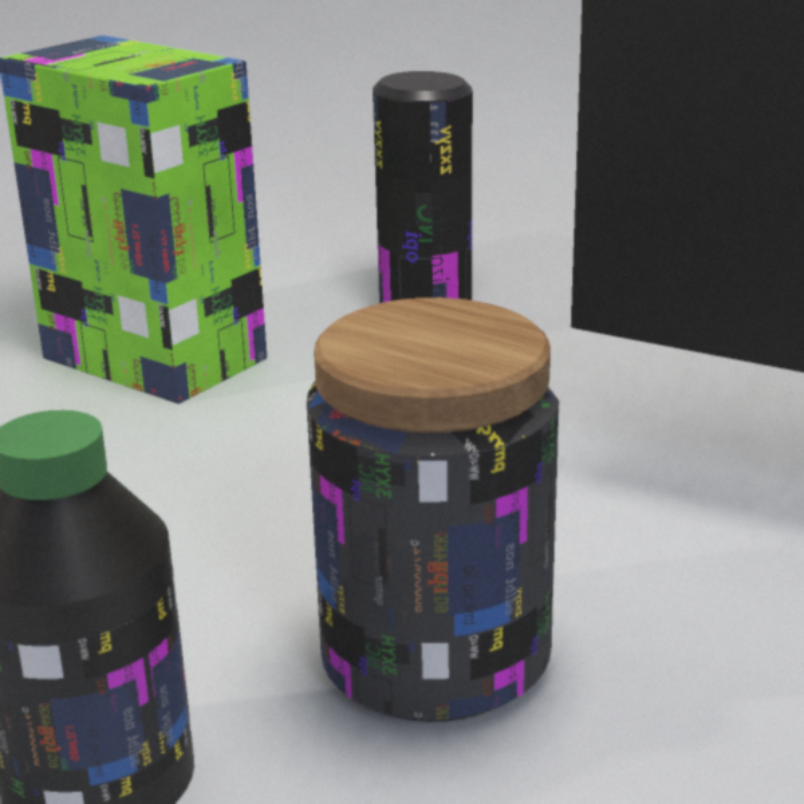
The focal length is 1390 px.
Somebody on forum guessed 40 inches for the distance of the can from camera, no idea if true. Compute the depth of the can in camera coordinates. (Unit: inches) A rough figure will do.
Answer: 29
